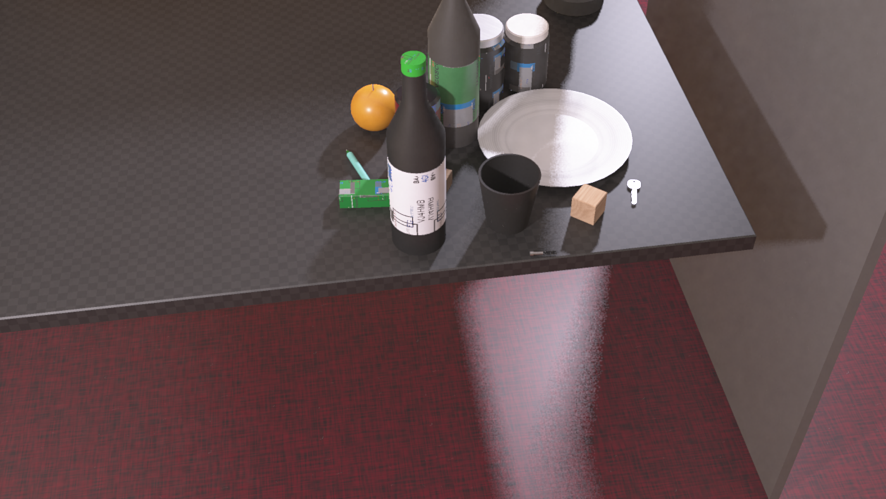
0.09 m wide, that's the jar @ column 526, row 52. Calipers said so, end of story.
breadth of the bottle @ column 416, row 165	0.1 m
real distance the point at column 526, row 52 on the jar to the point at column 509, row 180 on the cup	0.35 m
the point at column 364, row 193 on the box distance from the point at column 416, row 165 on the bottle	0.25 m
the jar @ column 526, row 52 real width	0.09 m
